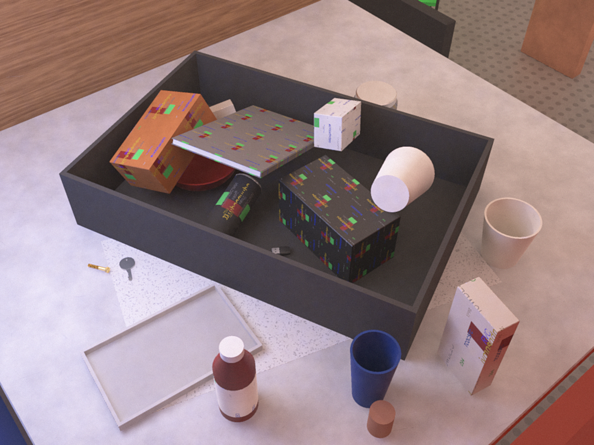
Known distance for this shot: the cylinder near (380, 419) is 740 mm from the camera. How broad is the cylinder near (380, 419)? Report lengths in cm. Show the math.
Depth = 74.0 cm (given)
Opposite edges: (368, 416), (393, 422)
Size in the image = sqrt((393 - 368)**2 + (422 - 416)**2) = 26 px
Focal length ~ 650 px
True size = depth * size in the image / focal length = 74.0 * 26 / 650 = 3.0 cm
